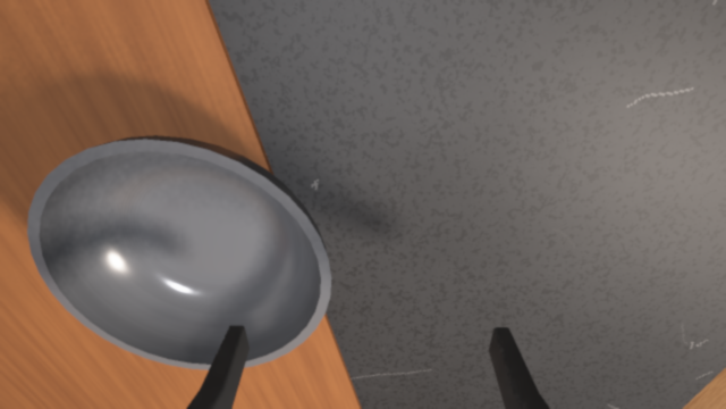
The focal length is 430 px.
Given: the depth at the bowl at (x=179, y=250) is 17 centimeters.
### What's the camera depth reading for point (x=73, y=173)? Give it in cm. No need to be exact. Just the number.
13

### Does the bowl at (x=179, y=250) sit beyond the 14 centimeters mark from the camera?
Yes.

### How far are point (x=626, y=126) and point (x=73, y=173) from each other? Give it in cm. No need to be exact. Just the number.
18

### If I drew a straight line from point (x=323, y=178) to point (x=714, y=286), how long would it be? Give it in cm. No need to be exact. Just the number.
17

